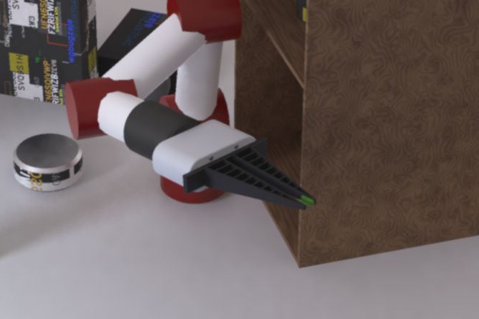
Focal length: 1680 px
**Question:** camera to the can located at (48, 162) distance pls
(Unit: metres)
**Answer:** 2.04

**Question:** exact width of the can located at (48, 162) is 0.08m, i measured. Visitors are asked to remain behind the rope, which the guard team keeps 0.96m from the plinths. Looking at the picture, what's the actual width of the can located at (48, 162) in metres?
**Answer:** 0.08

